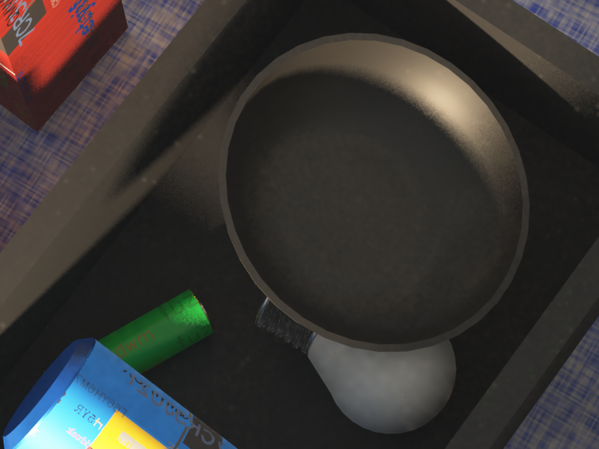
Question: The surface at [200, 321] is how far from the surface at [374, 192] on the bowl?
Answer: About 9 cm, straight-line.

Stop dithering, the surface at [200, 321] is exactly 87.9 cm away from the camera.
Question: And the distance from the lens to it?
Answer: Depth: 87.9 cm.

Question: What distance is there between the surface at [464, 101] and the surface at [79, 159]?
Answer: I get 15.8 cm.

